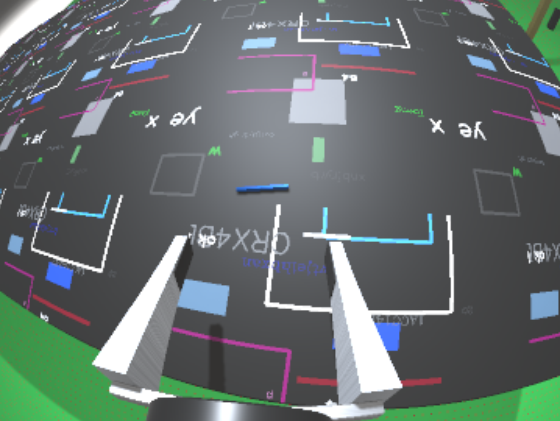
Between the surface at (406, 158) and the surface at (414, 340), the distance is 14.4 centimeters.
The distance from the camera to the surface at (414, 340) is 16 centimeters.
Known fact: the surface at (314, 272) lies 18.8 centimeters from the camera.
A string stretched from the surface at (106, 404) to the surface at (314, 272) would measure 110.2 centimeters.
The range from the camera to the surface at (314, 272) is 18.8 centimeters.
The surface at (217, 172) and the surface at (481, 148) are 24.6 centimeters apart.
